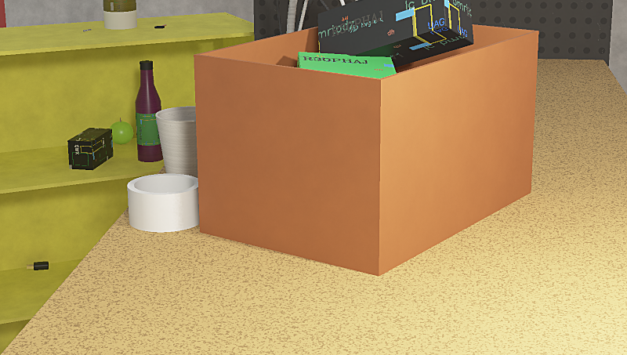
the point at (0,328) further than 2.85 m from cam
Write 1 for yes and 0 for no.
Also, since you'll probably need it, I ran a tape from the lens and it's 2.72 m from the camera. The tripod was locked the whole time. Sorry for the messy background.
0.
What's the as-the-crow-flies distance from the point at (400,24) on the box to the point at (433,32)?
Around 0.04 m.
